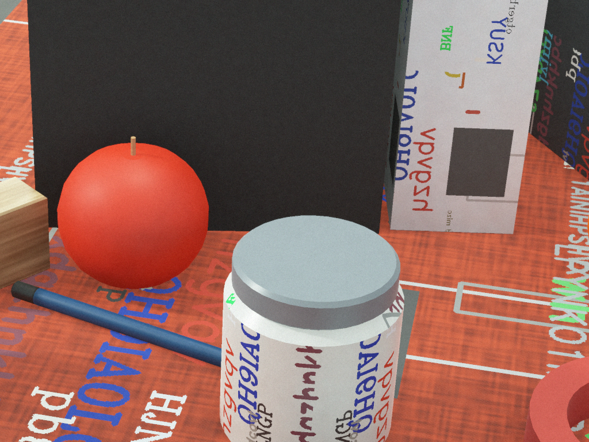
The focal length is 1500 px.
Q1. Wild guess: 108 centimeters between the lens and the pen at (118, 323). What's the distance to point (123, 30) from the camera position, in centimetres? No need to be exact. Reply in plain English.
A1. Roughly 81 centimeters from the viewpoint.

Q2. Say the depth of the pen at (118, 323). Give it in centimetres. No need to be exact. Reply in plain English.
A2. It's 78 centimeters away.

